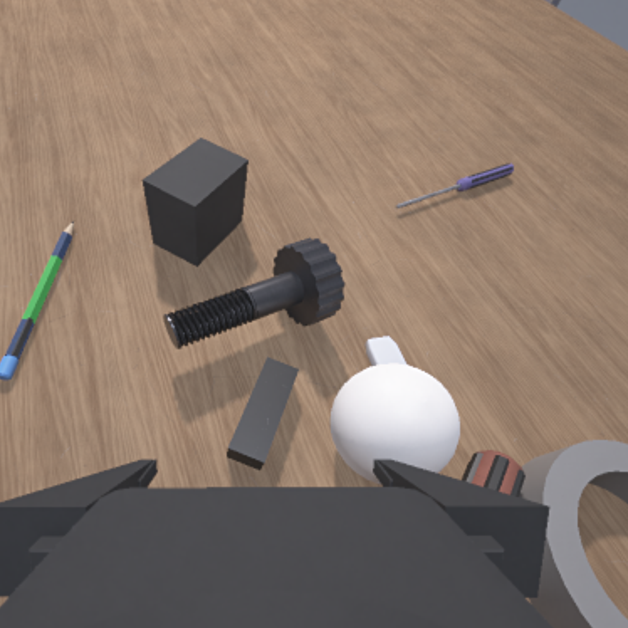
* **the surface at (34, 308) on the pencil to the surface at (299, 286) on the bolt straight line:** 5.8 inches
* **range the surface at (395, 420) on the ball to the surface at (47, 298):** 8 inches
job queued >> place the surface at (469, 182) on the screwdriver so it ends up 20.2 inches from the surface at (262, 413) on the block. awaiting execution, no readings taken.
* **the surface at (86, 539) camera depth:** 1.9 inches
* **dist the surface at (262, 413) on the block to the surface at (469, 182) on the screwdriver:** 11.9 inches
